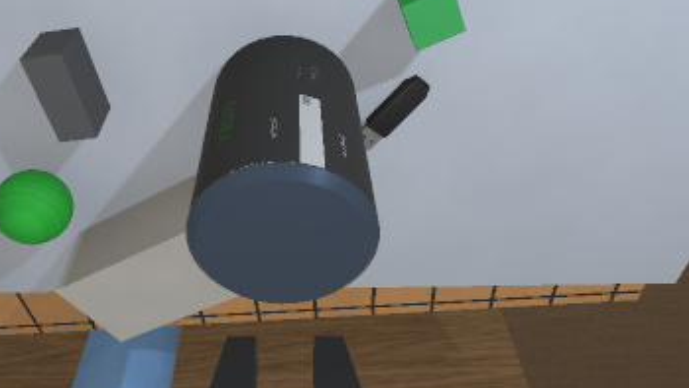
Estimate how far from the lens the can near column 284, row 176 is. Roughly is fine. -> About 19 centimeters.
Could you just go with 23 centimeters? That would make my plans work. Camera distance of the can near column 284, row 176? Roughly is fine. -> About 19 centimeters.
